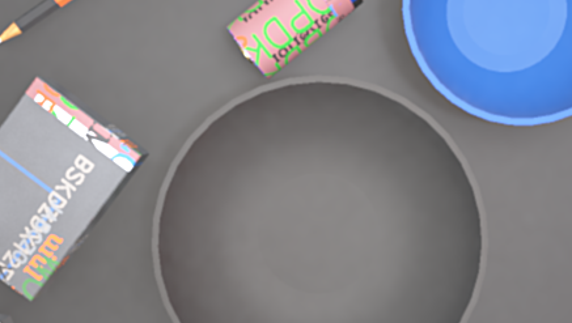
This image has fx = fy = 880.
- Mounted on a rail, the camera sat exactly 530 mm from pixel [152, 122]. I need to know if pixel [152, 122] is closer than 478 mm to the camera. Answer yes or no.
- no
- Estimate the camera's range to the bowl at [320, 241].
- 527 mm
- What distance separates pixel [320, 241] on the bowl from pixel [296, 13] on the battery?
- 136 mm
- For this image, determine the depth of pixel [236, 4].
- 526 mm
